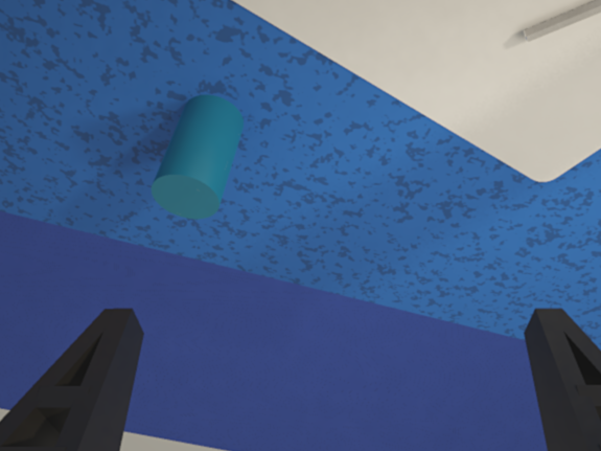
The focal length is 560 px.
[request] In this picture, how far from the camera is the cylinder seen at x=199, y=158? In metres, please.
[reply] 0.365m.
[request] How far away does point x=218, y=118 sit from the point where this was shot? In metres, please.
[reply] 0.39m.
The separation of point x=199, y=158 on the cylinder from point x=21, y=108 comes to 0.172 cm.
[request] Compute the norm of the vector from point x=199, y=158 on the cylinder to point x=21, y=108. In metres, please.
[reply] 0.172 cm can't be right. It looks like about 0.172m.
